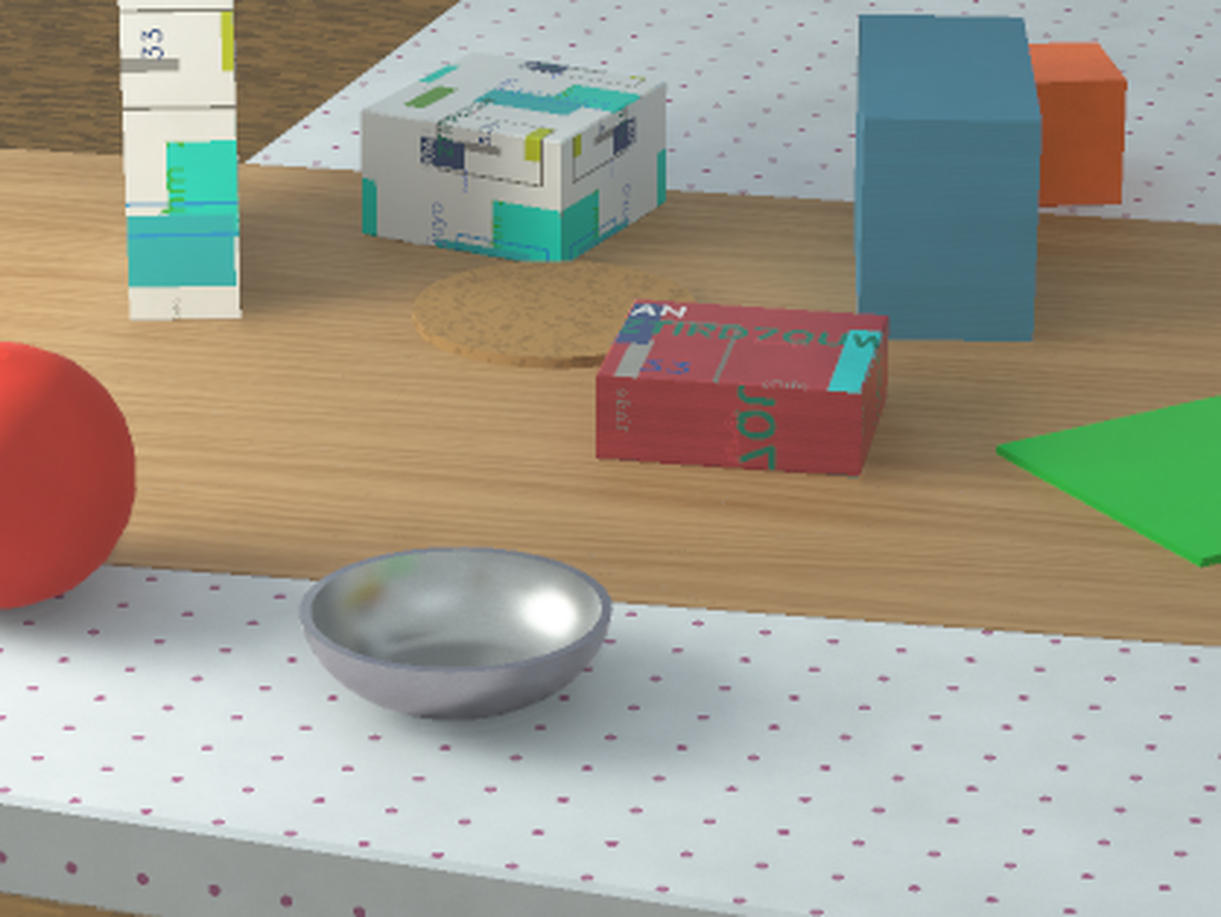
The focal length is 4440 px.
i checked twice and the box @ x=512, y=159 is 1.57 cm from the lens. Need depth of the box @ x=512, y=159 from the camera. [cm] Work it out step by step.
1.57 cm can't be right, so I'll go by the picture.
Actual span ≈ 11.1 cm
Endpoints: (363, 136), (663, 182)
Apparent span = √((663 − 363)² + (182 − 136)²) = 304 px
Depth = focal length × actual span ÷ apparent span = 4440 × 11.1 ÷ 304 = 162.1 cm
